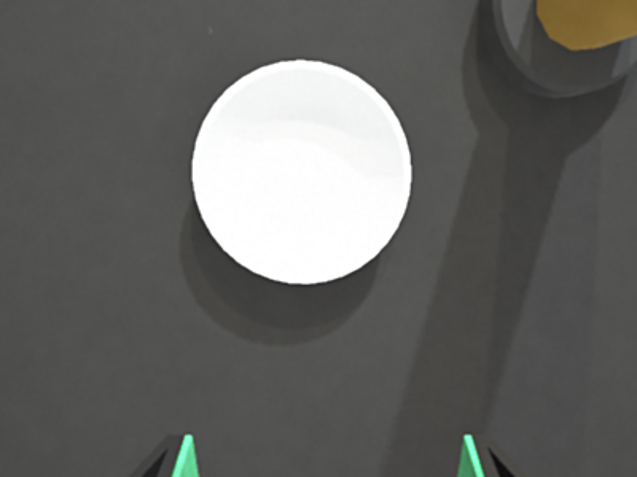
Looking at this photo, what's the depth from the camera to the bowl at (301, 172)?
11.3 inches
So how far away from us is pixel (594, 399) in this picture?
12.7 inches
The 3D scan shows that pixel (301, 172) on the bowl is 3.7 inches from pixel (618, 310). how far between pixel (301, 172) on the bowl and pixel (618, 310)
3.7 inches
